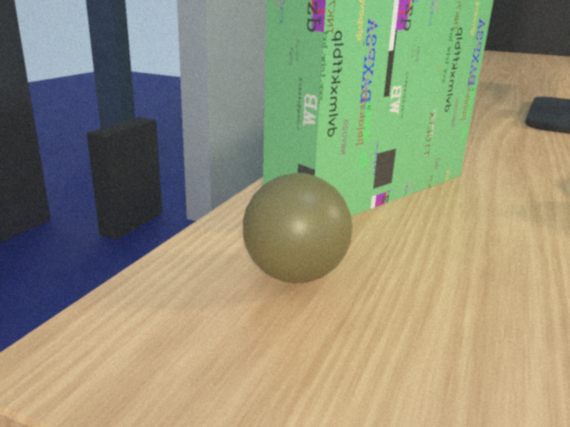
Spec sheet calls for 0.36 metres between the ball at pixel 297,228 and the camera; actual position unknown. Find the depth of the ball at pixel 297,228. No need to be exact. Relative to the camera, the ball at pixel 297,228 sits at a depth of 0.25 metres.
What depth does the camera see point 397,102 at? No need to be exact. The camera is separated from point 397,102 by 0.36 metres.
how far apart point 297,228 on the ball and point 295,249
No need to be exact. The distance from point 297,228 on the ball to point 295,249 is 0.01 metres.
